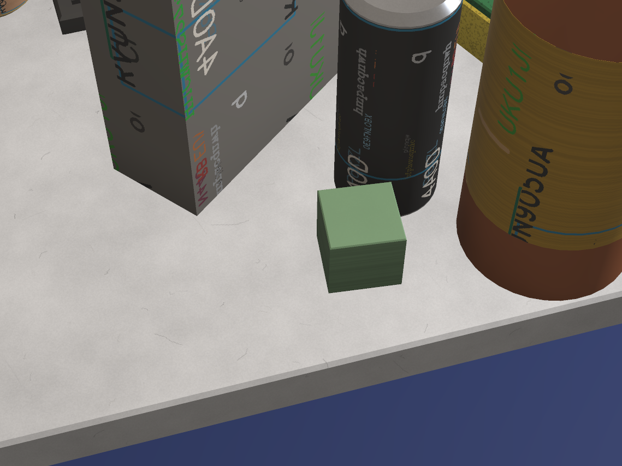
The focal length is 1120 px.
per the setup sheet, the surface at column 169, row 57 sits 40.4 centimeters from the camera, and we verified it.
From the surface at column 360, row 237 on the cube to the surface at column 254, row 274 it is 5.1 centimeters.
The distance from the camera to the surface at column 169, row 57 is 40.4 centimeters.
